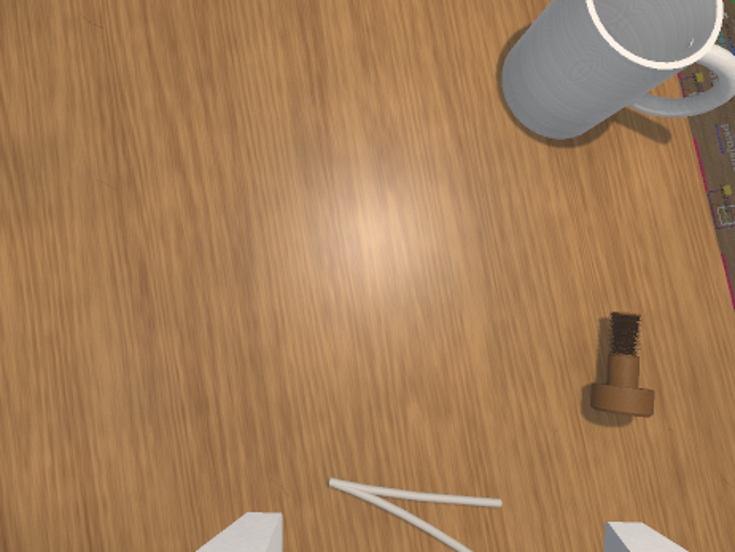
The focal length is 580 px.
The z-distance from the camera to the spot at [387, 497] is 292 millimetres.
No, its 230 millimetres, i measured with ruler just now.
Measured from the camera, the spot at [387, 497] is 230 millimetres away.
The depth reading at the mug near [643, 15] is 224 millimetres.
